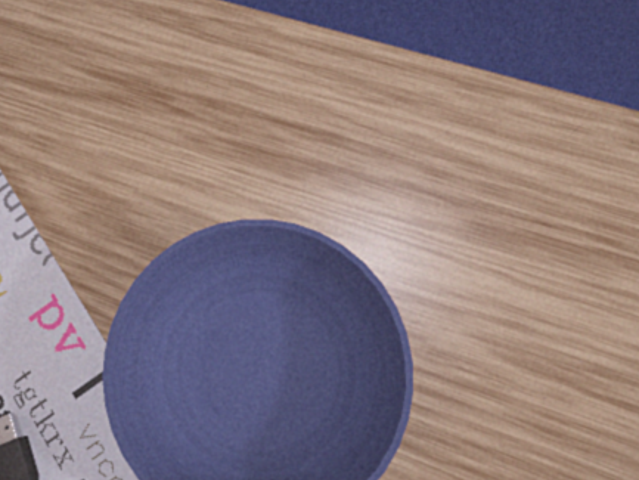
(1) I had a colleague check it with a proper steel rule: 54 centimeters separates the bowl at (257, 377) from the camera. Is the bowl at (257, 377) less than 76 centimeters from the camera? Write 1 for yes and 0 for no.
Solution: 1
